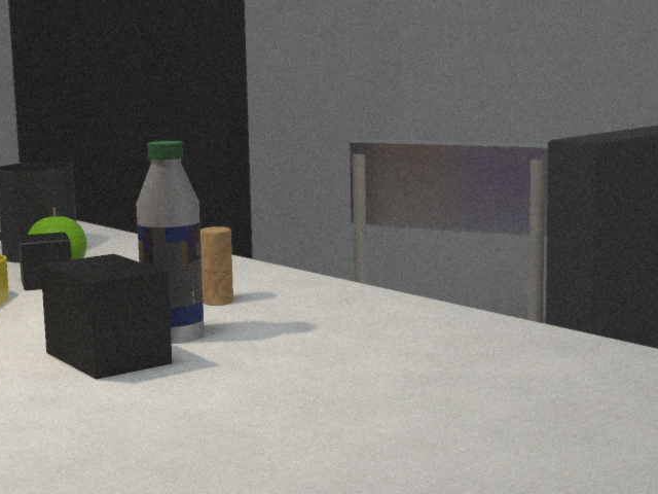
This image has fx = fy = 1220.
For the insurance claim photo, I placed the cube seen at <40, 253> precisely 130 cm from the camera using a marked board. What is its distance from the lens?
130 cm
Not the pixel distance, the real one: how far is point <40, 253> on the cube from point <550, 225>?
around 110.4 cm
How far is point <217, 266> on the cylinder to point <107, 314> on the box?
around 24.7 cm
